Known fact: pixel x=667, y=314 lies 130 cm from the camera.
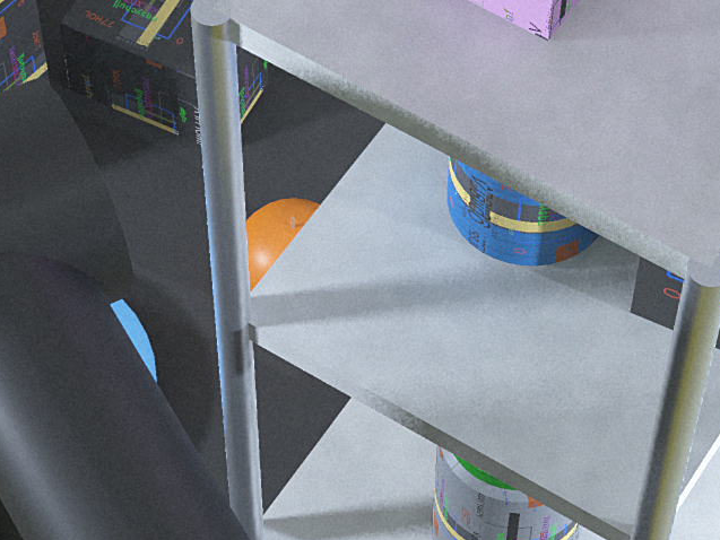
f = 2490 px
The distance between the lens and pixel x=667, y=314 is 130 cm.
